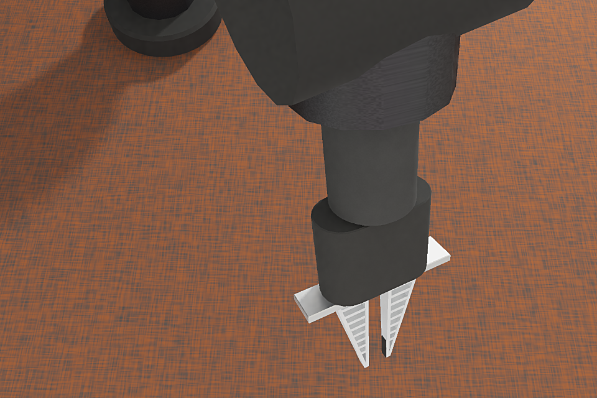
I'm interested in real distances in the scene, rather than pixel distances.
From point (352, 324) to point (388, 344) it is 0.047m.
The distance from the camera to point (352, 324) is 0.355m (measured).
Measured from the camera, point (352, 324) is 0.355m away.
